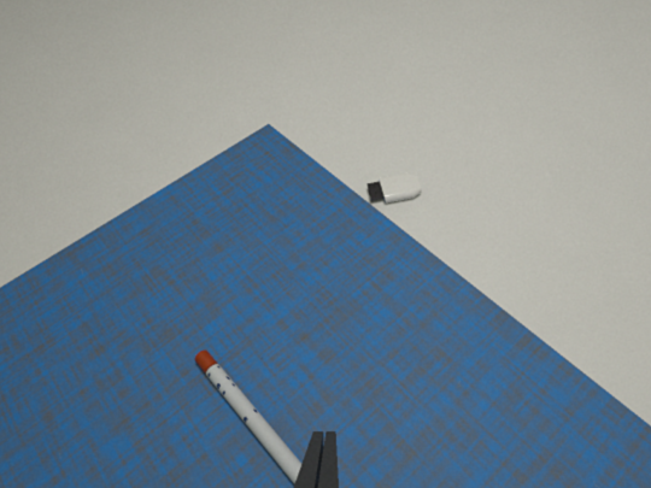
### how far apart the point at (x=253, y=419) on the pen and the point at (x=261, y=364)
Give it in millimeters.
about 34 mm

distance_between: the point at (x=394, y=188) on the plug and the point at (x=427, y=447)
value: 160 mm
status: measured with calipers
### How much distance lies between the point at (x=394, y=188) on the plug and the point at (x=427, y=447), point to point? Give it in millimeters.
160 mm

